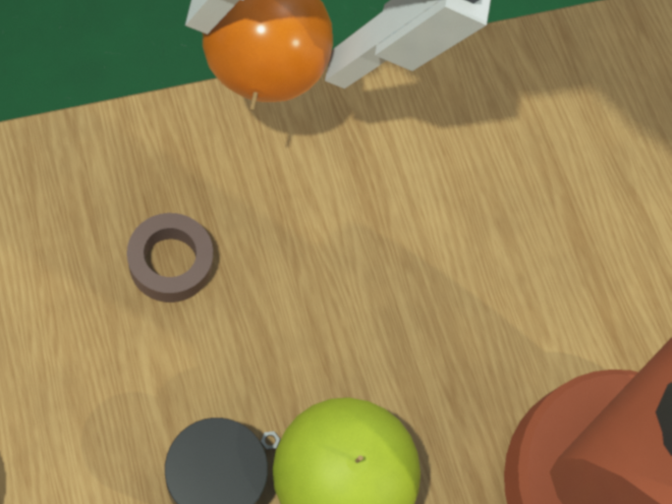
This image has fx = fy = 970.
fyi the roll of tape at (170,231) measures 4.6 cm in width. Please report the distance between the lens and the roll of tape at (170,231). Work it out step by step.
Real size ~ 4.6 cm, as given
Opposite edges: (127, 257), (212, 257)
Size in the image = 212 - 127 = 85 px
Depth = focal length * real size / size in the image = 970 * 4.6 / 85 = 52.5 cm
